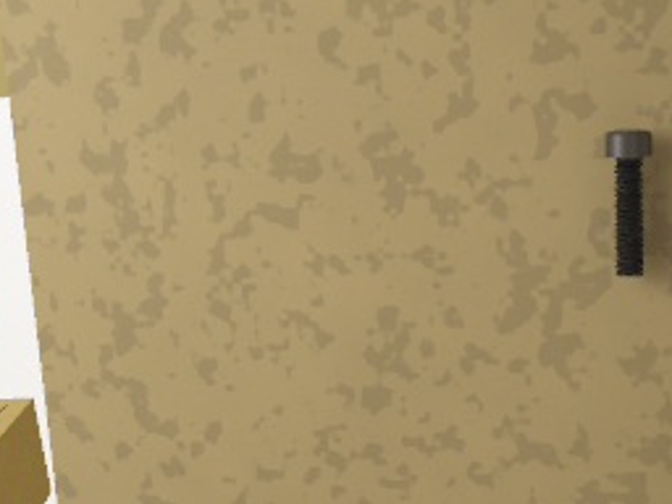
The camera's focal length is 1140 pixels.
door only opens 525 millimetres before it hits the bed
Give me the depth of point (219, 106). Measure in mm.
339 millimetres.
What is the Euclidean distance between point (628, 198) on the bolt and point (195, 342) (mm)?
138 millimetres.
